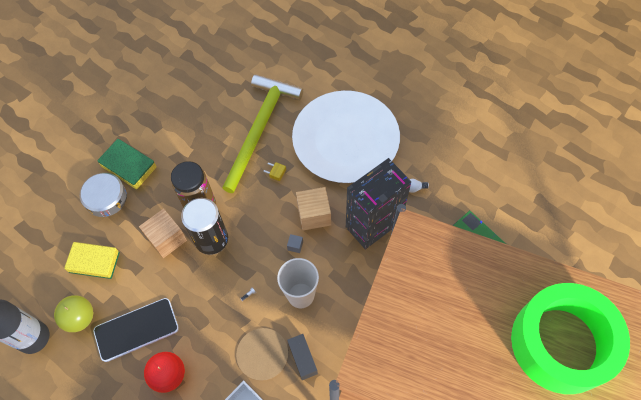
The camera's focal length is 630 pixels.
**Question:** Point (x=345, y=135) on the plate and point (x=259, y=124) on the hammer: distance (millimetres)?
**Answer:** As the crow flies, point (x=345, y=135) on the plate to point (x=259, y=124) on the hammer is 179 millimeters.

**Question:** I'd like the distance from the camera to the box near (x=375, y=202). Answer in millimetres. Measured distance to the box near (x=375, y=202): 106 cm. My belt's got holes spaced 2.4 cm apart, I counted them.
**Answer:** The distance between the lens and the box near (x=375, y=202) is 1060 millimeters.

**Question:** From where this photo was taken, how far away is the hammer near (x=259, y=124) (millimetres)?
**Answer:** Relative to the camera, the hammer near (x=259, y=124) sits at a depth of 1309 millimeters.

